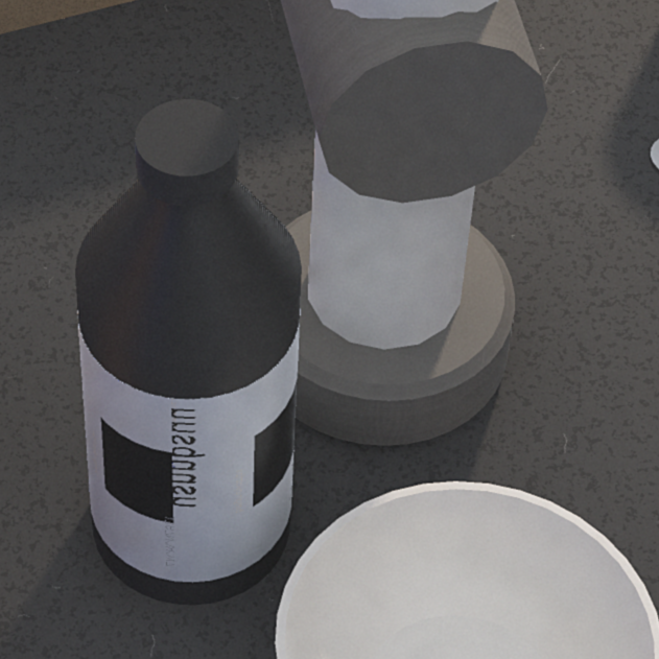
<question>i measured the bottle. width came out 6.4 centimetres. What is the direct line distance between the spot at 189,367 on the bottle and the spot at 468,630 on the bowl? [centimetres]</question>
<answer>Around 15.3 centimetres.</answer>
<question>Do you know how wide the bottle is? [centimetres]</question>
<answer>6.4 centimetres.</answer>
